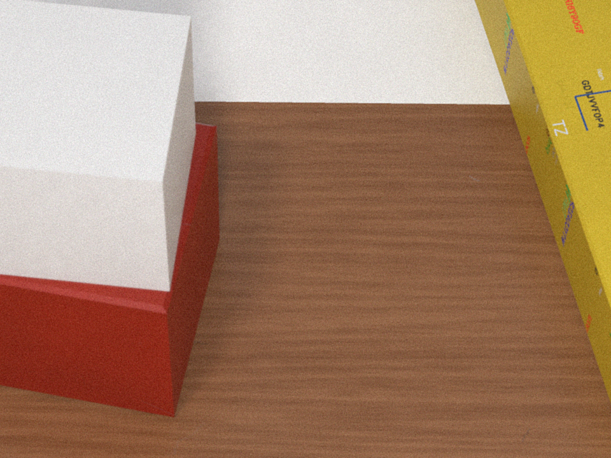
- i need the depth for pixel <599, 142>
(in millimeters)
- about 484mm
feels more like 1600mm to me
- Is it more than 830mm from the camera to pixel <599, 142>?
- no
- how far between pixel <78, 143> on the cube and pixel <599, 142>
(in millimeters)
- about 150mm
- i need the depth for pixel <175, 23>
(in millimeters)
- about 413mm
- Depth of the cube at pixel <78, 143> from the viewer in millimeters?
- about 395mm
